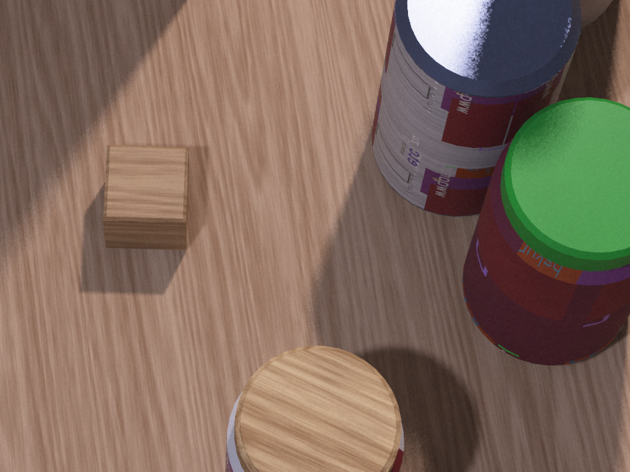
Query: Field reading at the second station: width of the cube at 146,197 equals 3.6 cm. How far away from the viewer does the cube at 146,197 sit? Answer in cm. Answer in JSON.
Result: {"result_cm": 97}
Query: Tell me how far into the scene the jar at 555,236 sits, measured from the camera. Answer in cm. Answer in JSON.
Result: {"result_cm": 86}
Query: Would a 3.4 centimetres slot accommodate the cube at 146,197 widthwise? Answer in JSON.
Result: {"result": false}
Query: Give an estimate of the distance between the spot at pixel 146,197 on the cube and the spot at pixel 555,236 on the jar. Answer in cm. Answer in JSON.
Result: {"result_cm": 19.4}
